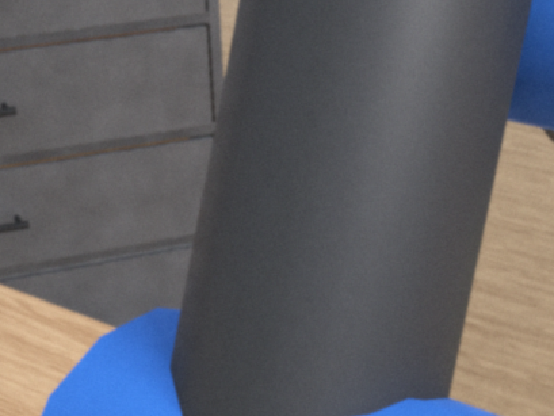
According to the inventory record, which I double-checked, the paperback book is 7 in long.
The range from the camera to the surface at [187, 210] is 83 in.
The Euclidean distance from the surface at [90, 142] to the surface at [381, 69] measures 66 in.
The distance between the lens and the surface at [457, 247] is 16 in.
